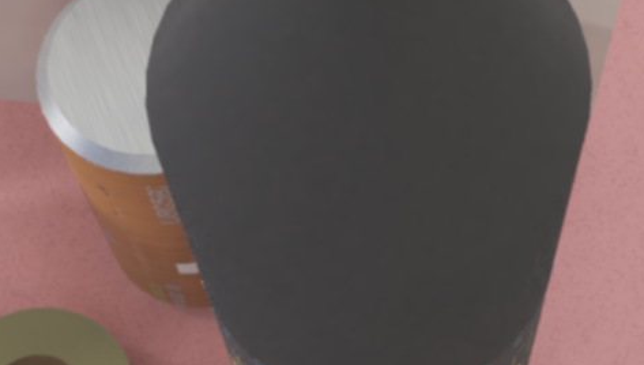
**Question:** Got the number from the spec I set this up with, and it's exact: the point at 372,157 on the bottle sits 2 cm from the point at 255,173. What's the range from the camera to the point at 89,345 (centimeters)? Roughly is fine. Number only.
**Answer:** 44

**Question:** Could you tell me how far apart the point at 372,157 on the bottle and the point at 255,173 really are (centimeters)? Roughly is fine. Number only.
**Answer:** 2

